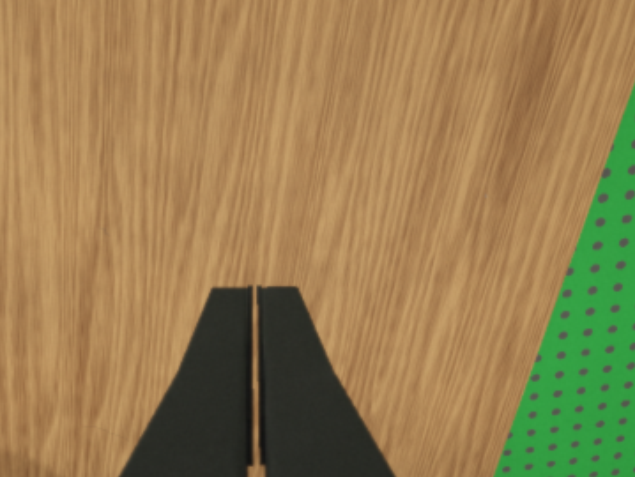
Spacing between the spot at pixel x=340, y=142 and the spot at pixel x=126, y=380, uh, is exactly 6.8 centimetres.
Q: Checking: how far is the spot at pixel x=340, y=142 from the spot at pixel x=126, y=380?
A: 6.8 centimetres
